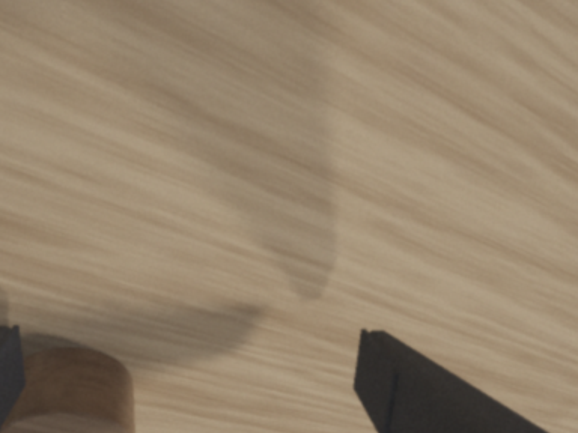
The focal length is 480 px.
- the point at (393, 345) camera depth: 10.3 centimeters
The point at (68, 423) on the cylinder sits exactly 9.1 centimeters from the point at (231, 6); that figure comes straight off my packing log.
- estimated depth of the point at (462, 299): 13.9 centimeters
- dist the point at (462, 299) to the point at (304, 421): 6.2 centimeters
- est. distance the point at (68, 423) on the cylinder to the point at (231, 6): 9.1 centimeters
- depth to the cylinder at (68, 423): 9.6 centimeters
